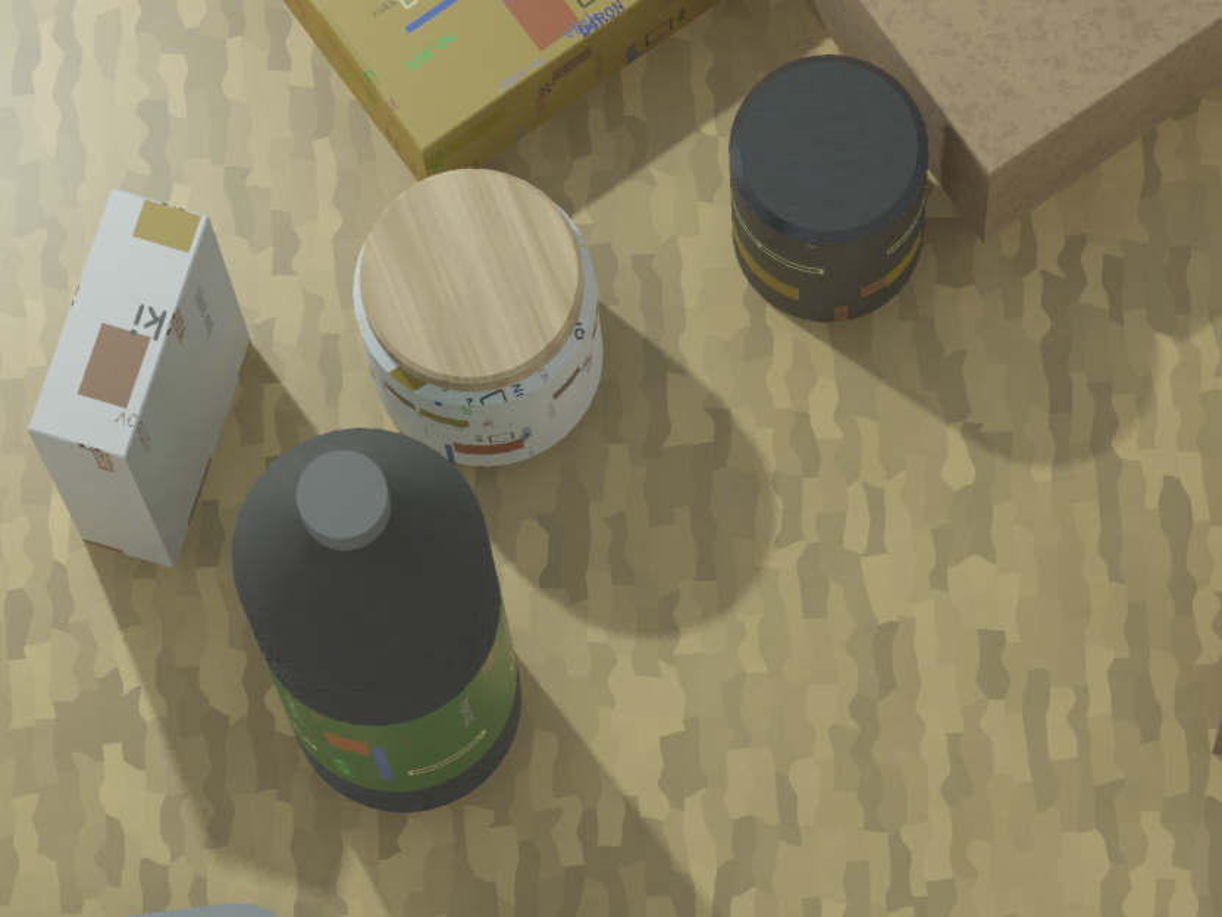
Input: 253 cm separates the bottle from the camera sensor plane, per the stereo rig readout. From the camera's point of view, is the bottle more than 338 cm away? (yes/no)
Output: No.
